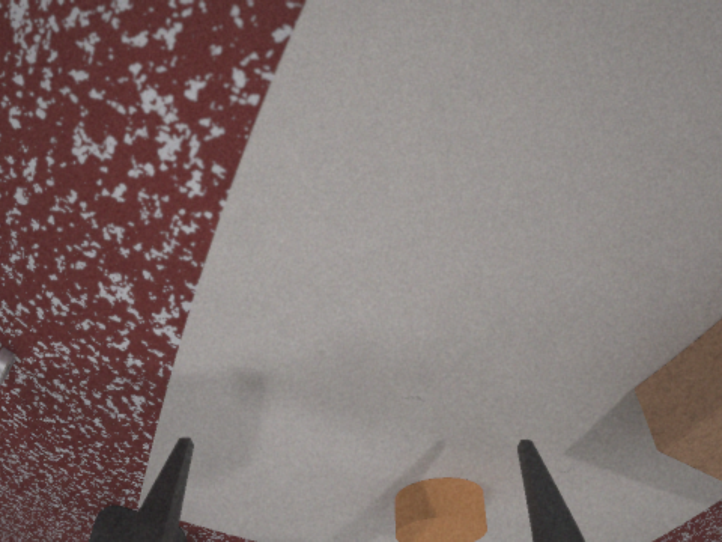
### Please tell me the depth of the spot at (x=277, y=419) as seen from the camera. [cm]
14

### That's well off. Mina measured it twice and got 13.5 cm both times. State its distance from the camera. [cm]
13.5

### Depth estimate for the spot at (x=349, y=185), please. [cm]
8.9

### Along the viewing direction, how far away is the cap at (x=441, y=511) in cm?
14.4

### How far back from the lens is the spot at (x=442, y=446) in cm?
14.2

